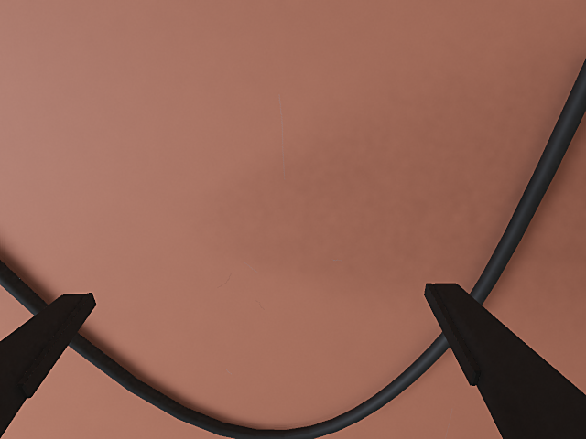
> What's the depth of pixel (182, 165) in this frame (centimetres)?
11.4 centimeters
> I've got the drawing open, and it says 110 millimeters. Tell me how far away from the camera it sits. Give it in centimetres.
11 centimeters
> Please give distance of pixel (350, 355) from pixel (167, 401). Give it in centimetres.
8 centimeters
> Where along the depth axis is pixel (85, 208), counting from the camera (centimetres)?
11.6 centimeters
